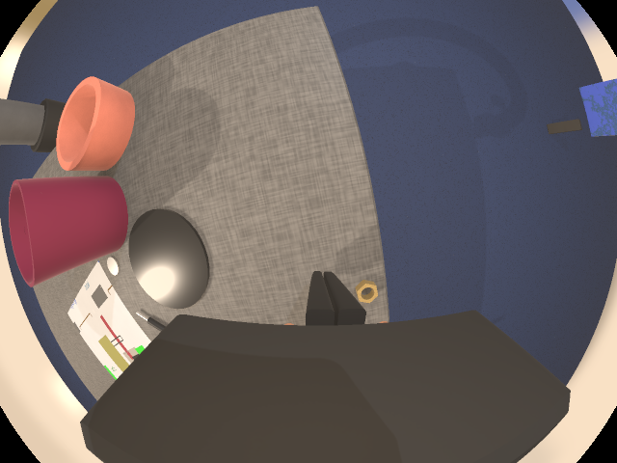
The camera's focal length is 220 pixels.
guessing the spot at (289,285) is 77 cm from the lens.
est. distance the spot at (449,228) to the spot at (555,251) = 106 cm
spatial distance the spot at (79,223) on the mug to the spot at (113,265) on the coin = 9 cm
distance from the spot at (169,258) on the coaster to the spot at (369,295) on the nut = 18 cm
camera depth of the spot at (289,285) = 17 cm
